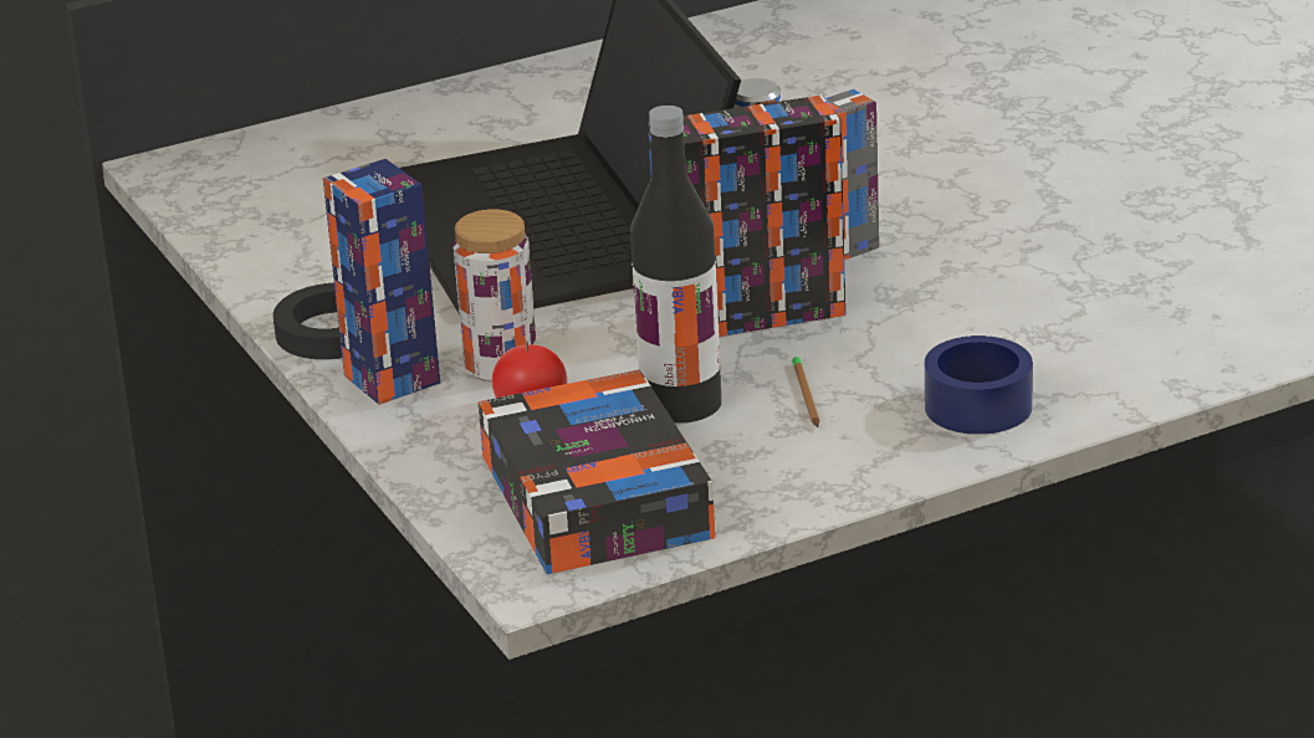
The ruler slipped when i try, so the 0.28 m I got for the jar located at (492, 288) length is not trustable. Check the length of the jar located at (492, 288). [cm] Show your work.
Distance from the camera: about 324.8 cm
Edges: (487, 210), (500, 357)
Size in pixels = sqrt((500 - 487)^2 + (357 - 210)^2) = 148 px
Focal length: about 3450 px
True size = distance from the camera * size in pixels / focal length = 324.8 * 148 / 3450 = 13.9 cm
